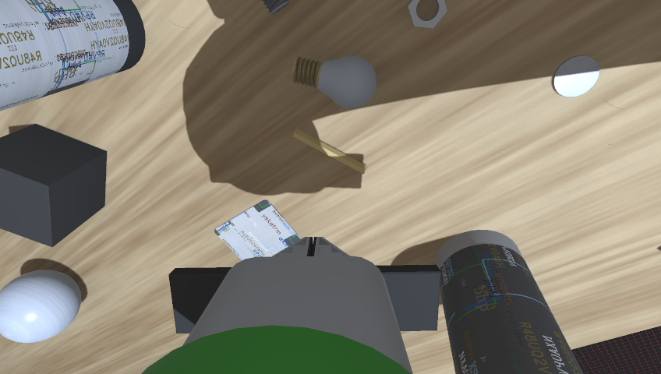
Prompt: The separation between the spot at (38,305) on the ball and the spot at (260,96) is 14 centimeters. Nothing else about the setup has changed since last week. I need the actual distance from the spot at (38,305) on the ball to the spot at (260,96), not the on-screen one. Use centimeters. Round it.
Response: 14 centimeters

